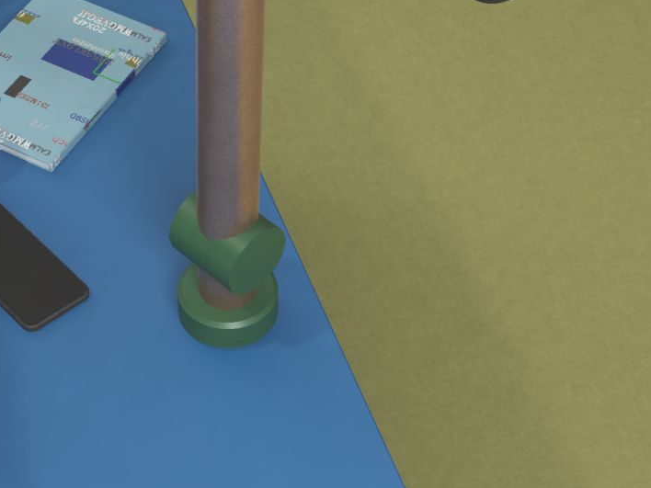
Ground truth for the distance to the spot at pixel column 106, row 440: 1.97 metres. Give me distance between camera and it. 1.97 metres.
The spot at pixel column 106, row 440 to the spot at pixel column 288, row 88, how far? 1.91 metres.
